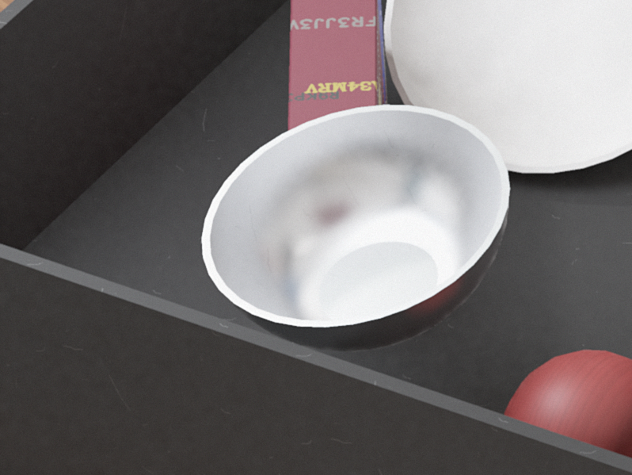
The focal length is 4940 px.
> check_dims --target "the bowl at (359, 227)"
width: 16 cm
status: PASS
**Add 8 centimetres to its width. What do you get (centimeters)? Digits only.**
24

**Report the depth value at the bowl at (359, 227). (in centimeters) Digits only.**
262

